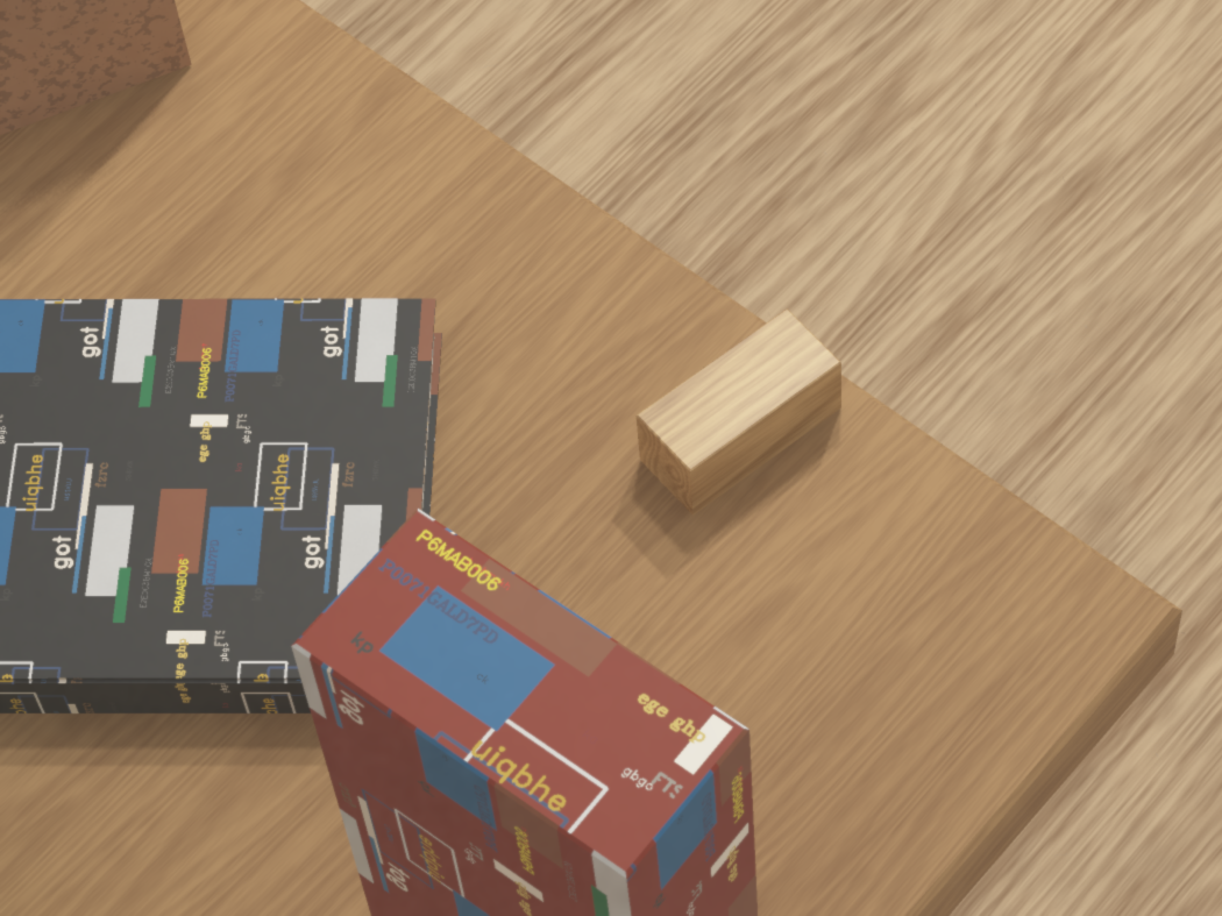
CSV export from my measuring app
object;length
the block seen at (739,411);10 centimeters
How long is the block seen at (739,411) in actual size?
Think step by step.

Physical span ≈ 10.0 cm (your figure)
So the length is 10.0 cm.
